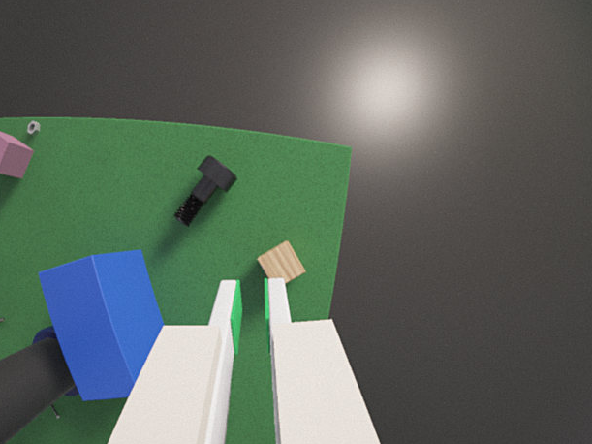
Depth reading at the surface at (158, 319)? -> 29 cm
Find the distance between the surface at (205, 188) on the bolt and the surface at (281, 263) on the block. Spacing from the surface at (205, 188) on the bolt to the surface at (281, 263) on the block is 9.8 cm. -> 9.8 cm
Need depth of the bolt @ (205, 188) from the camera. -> 28.1 cm
